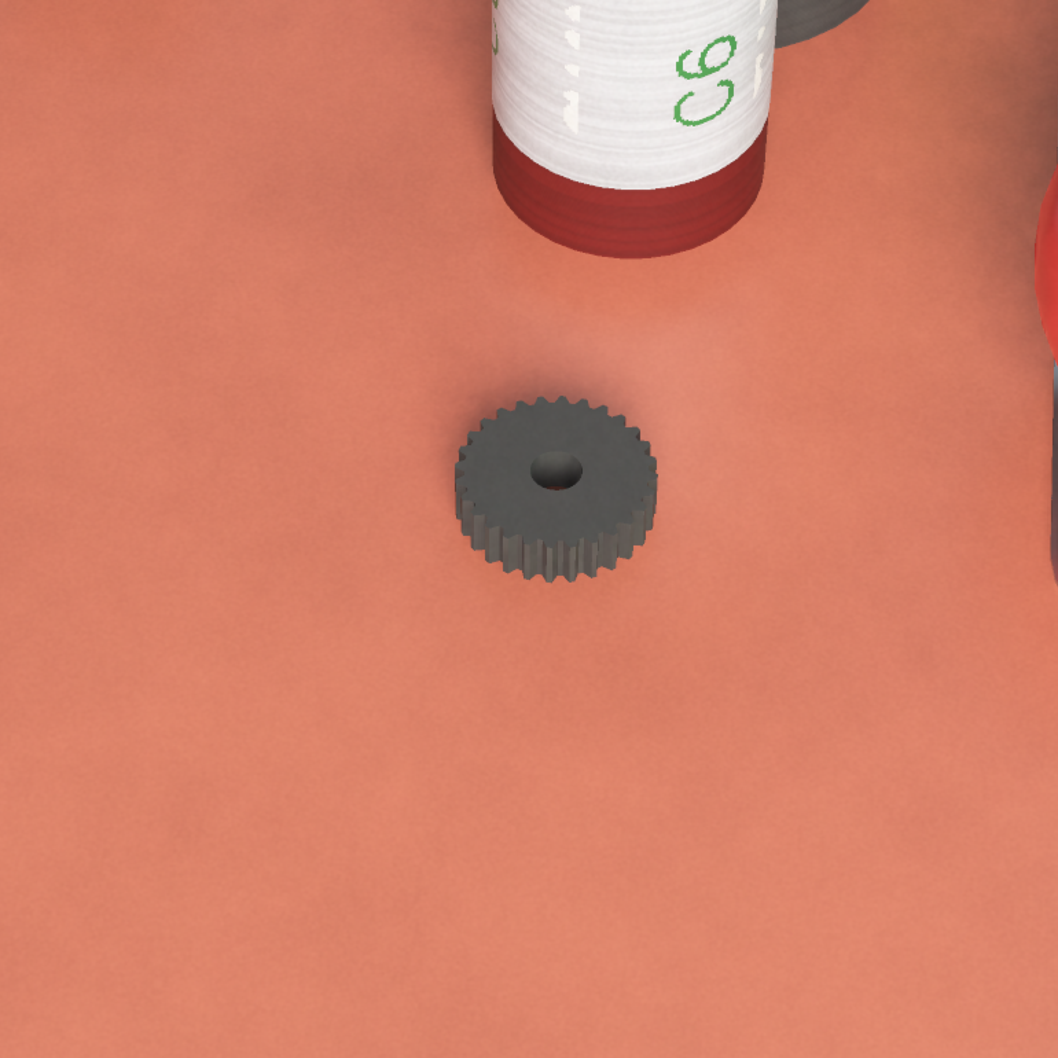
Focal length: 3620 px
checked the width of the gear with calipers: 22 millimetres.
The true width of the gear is 22 millimetres.
